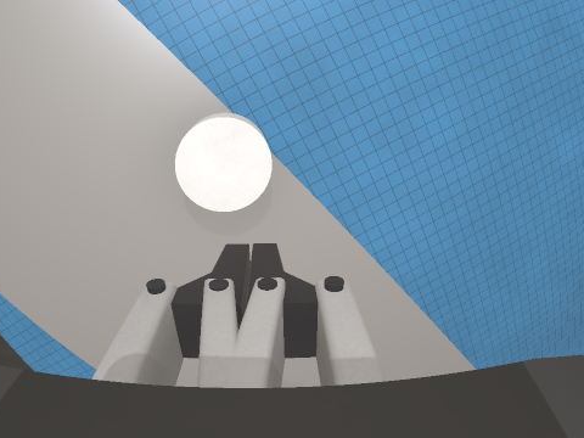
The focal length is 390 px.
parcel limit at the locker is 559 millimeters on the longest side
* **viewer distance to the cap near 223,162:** 193 millimeters.
